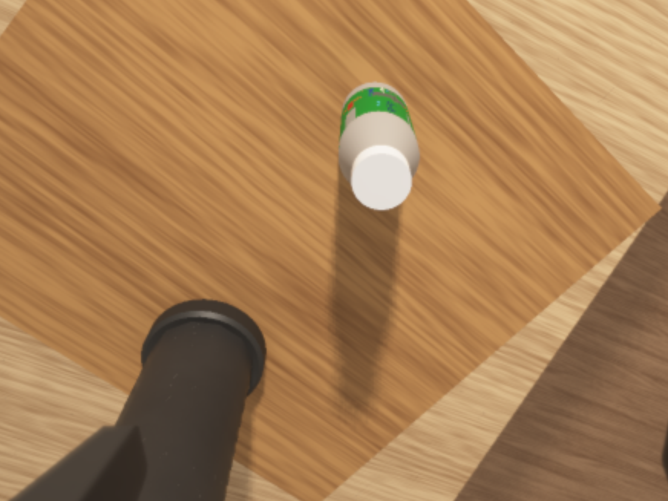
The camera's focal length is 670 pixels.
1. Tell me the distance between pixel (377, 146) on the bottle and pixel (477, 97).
Estimated: 0.137 m.
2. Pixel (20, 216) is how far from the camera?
Approximately 0.488 m.
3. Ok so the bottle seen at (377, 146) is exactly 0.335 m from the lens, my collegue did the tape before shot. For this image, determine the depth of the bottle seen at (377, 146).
According to the information above, 0.335 m.
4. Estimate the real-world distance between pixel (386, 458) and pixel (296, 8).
It comes to 0.375 m.
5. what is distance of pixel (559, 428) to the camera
1.691 m from the camera.
